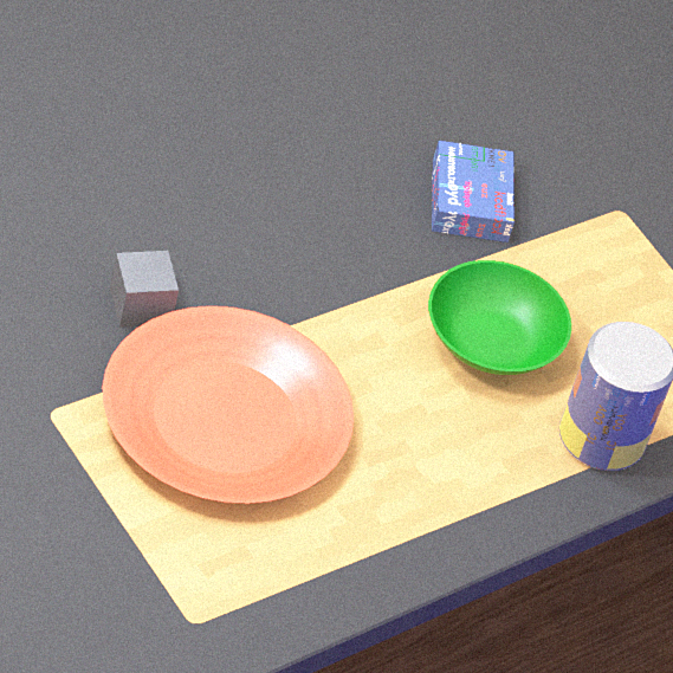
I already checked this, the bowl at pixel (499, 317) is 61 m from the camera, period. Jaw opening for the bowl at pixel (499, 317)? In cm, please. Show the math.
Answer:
61 m can't be right, so I'll go by the picture.
Distance ≈ 280.1 cm
Edges: (431, 317), (570, 317)
Apparent span = 570 - 431 = 139 px
Focal length ≈ 3350 px
True span = distance · apparent span / focal length = 280.1 · 139 / 3350 = 11.6 cm
